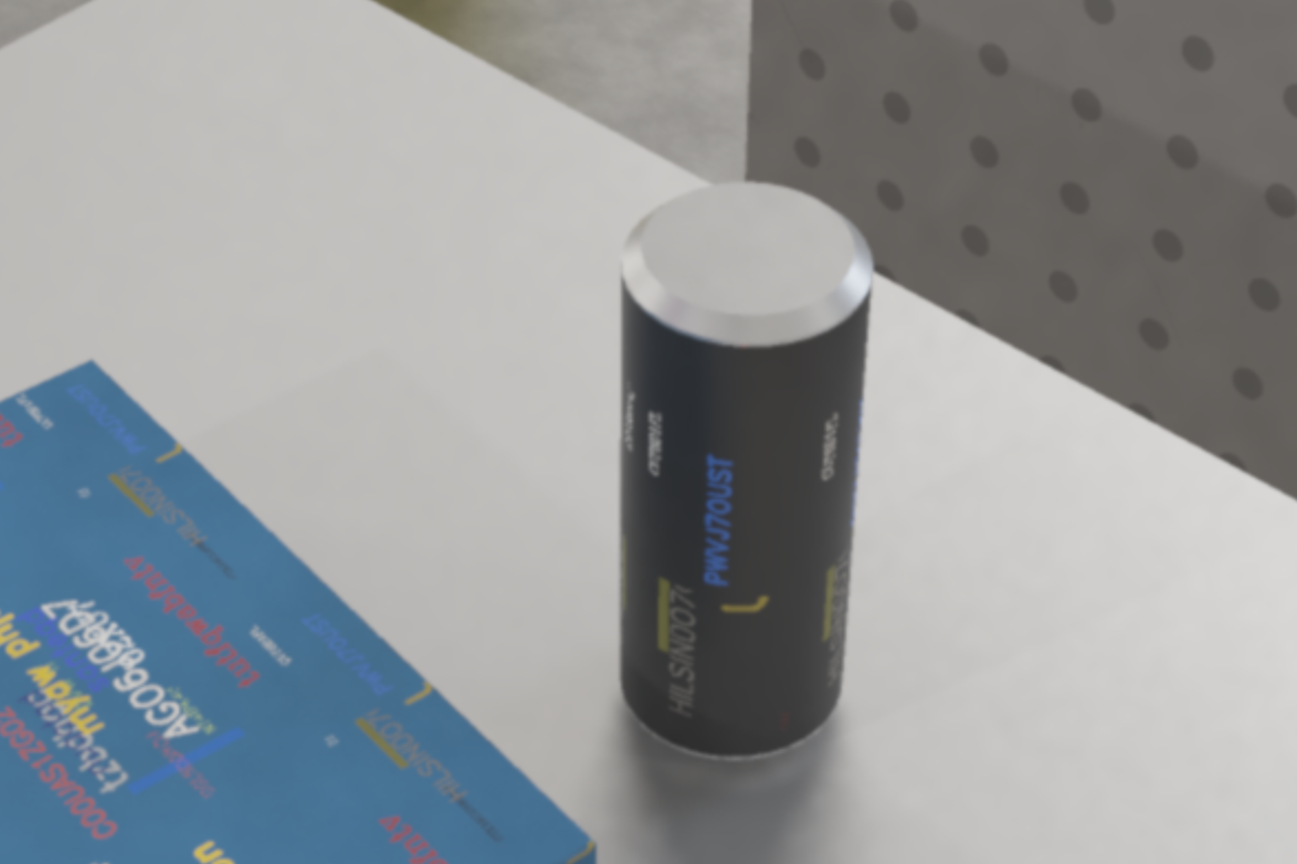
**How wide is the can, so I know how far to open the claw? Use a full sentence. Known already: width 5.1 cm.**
The width across the can works out to 5.1 cm.

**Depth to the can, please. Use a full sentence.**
The camera is separated from the can by 64.9 cm.

